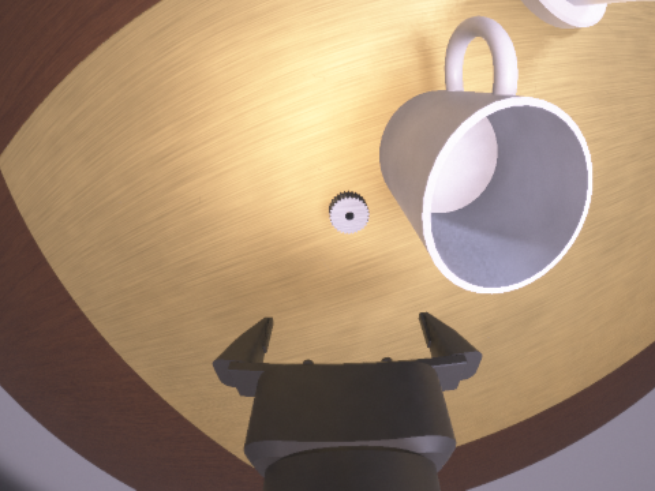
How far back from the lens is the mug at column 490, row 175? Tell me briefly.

Roughly 18.3 cm.

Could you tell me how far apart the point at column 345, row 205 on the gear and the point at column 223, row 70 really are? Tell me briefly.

Around 11.2 cm.

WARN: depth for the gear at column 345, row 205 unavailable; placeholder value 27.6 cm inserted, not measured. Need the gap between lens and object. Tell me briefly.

18.4 cm, roughly.

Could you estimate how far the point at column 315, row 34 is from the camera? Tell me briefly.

Roughly 14.6 cm from the viewpoint.

